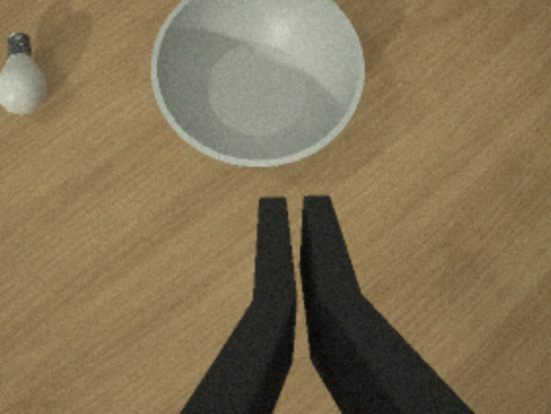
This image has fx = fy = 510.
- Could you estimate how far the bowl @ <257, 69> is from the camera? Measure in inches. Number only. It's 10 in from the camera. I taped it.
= 10
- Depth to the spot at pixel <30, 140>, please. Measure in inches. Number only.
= 9.7
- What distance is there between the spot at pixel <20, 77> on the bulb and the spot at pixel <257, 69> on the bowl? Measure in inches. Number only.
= 4.7
